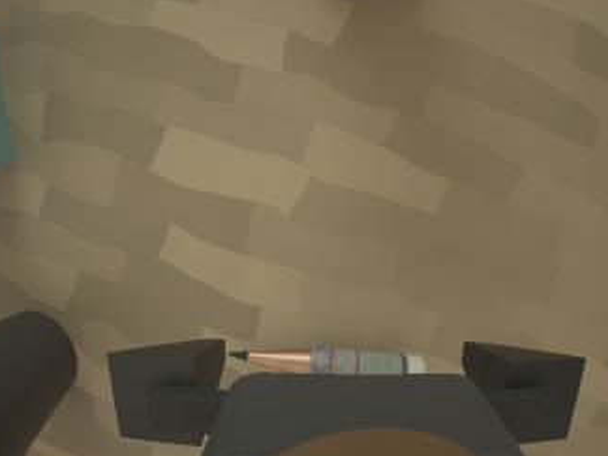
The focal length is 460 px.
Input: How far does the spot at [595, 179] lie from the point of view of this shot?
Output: It's about 199 millimetres away.
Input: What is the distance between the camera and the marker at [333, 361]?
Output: I'd estimate 199 millimetres.
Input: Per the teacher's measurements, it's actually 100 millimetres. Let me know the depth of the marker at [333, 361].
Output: 100 millimetres, as you mentioned.
